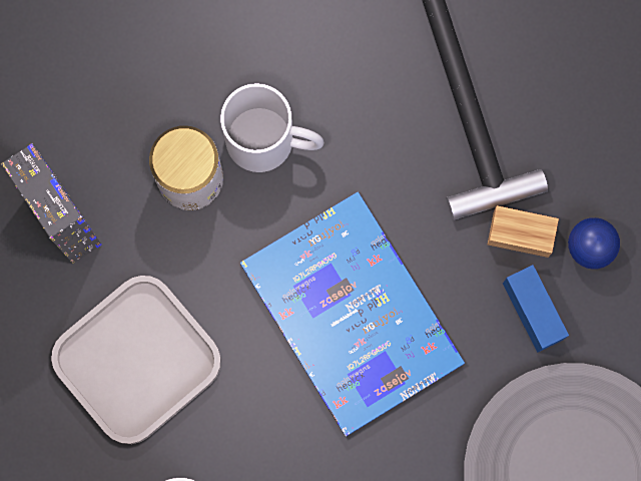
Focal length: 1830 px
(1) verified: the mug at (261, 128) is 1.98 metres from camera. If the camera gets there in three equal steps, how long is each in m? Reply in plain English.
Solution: That comes to 0.66 metres.
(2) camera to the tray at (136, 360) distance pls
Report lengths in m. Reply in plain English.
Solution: 1.94 metres.
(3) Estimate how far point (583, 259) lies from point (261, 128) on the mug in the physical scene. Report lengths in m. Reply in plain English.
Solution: I get 0.37 metres.
